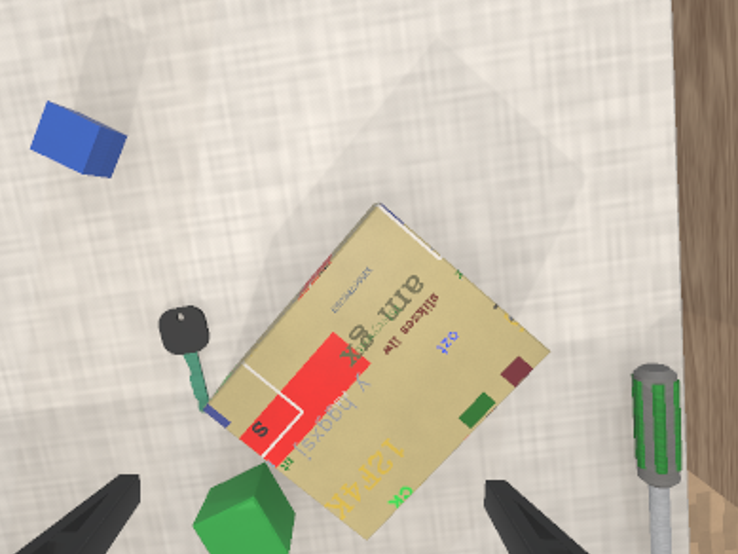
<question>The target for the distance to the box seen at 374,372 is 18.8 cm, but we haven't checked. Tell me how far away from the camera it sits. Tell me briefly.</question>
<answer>20.6 cm.</answer>
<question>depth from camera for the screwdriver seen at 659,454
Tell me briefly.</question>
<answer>Estimated at 24.7 cm.</answer>
